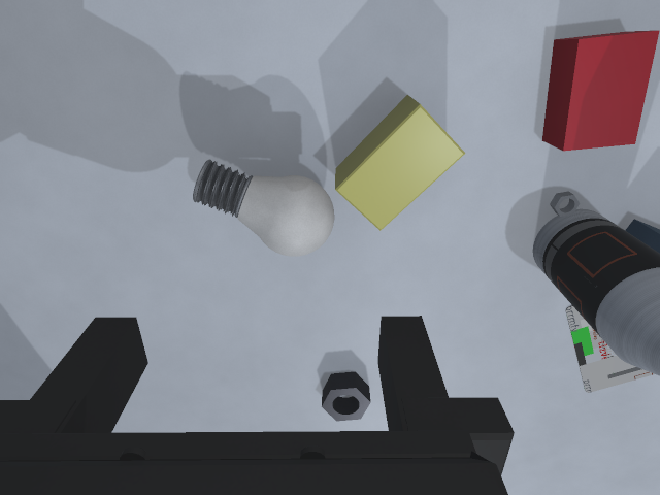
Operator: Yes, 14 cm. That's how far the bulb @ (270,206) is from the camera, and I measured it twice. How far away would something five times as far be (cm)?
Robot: 70 cm
